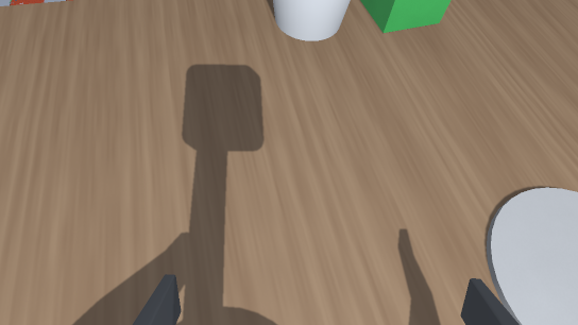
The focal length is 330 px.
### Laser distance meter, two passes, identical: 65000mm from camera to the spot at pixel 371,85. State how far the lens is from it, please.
About 226mm, going by the photo. Is 65000mm a typo?

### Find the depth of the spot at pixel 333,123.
207mm

